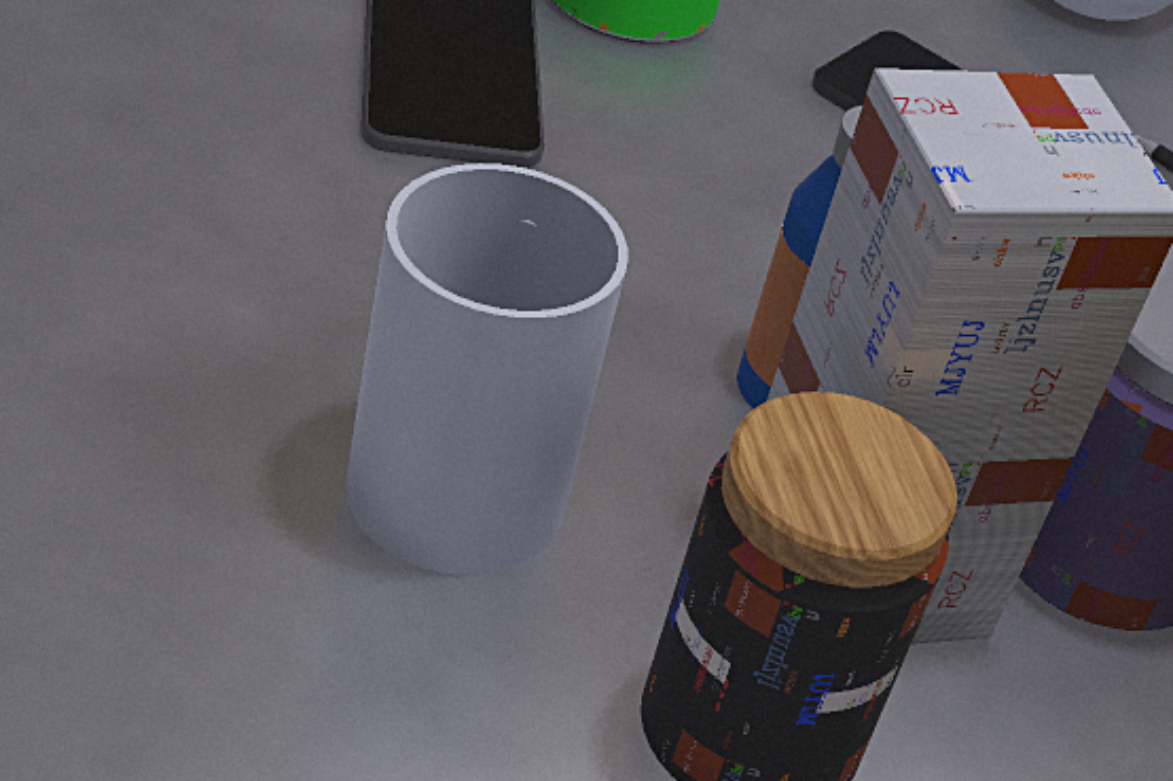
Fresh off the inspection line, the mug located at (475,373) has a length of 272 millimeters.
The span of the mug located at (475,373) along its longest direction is 272 millimeters.
